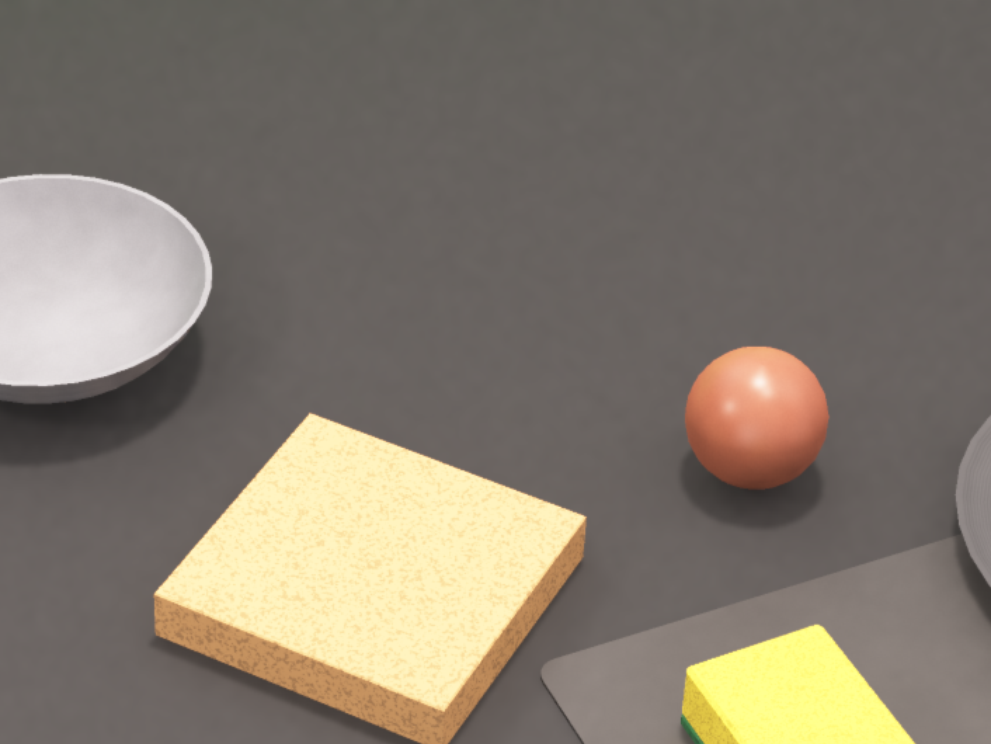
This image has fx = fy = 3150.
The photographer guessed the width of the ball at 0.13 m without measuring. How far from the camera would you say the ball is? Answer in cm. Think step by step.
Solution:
Actual size ≈ 6.5 cm
Edge pixels: (685, 418), (827, 418)
Size in pixels = 827 - 685 = 142 px
Distance = focal length × actual size / size in pixels = 3150 × 6.5 / 142 = 144.2 cm
